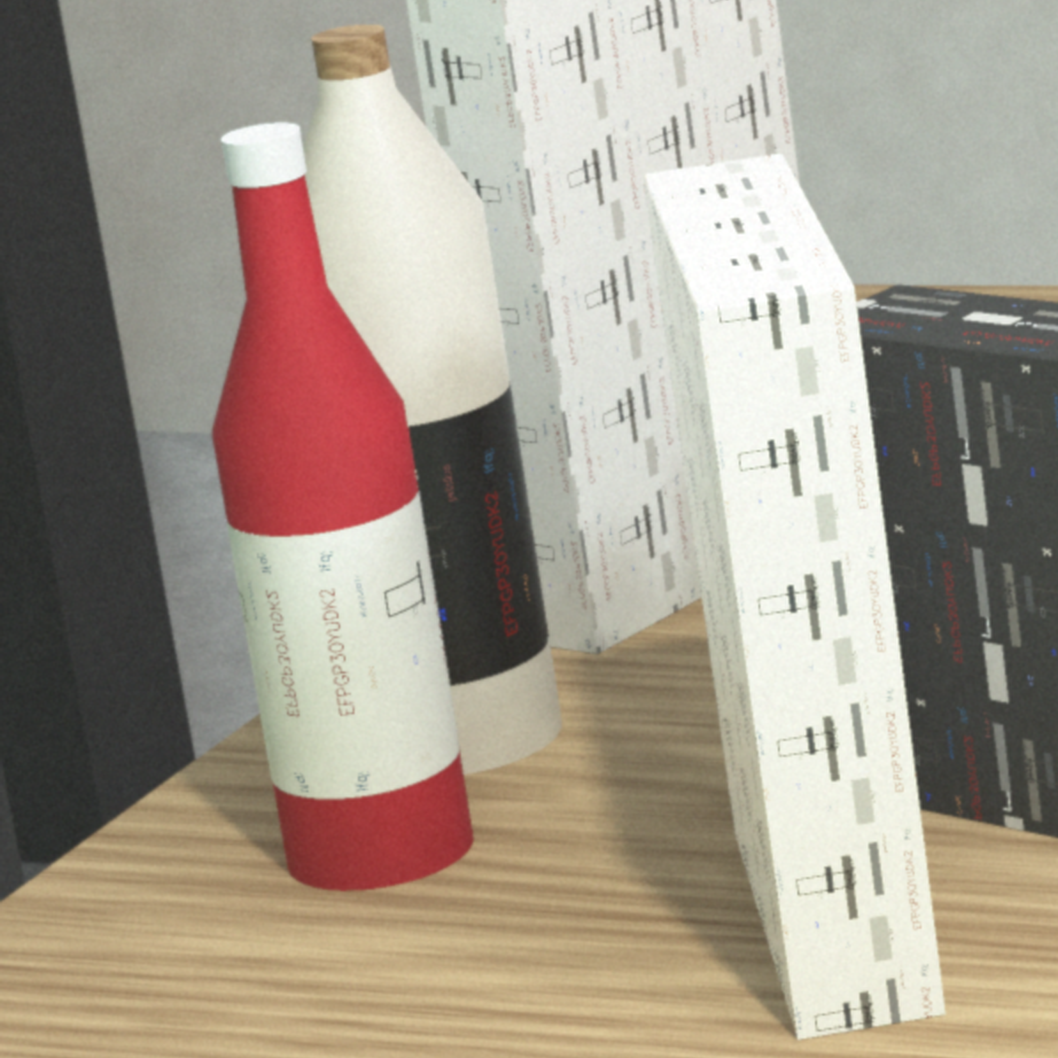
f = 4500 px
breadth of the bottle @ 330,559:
0.07 m
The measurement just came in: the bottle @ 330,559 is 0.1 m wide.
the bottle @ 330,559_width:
0.1 m
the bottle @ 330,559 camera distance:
2.35 m
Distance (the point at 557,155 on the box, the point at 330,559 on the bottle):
0.38 m
